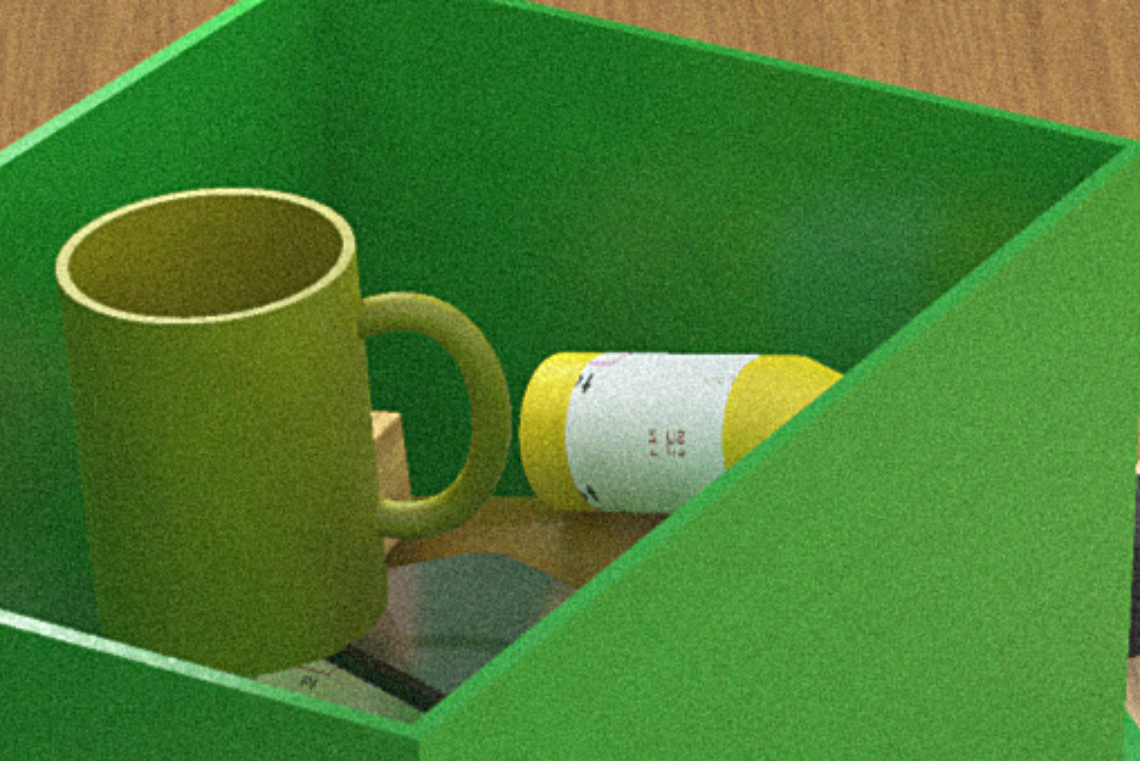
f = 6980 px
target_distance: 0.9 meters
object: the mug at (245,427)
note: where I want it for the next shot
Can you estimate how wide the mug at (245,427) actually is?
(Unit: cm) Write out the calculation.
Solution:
Distance from the camera ≈ 180.3 cm
Edges: (80, 450), (507, 398)
Size in pixels = √((507 − 80)² + (450 − 398)²) = 430 px
True size = distance from the camera × size in pixels ÷ focal length = 180.3 × 430 ÷ 6980 = 11.1 cm
